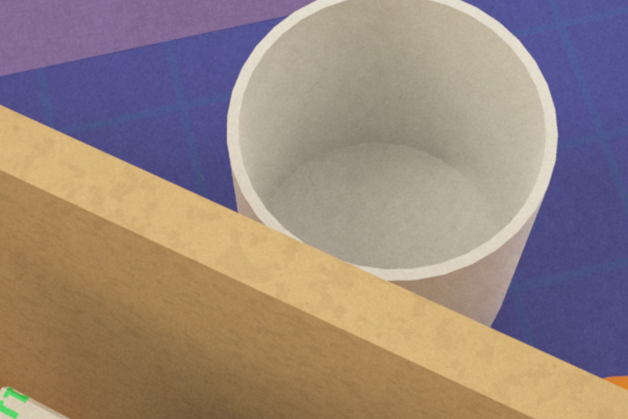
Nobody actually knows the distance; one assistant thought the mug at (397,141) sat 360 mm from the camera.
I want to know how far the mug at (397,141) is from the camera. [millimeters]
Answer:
~430 mm
